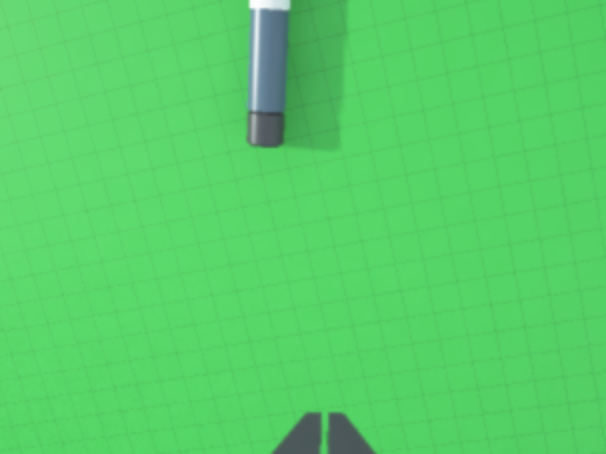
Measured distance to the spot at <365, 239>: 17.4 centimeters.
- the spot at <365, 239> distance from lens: 17.4 centimeters
